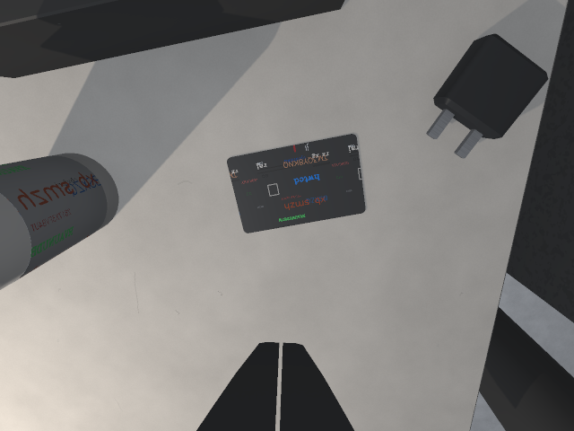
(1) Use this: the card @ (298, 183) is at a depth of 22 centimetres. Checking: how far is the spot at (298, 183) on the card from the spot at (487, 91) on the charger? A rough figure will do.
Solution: ~12 centimetres
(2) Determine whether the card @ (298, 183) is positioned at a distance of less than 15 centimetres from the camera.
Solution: No
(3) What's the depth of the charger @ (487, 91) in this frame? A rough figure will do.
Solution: ~18 centimetres
